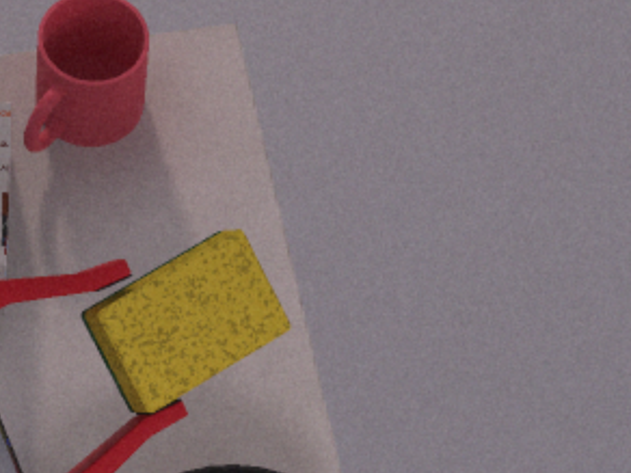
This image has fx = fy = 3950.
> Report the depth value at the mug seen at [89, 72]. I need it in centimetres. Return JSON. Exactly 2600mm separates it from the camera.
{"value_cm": 260}
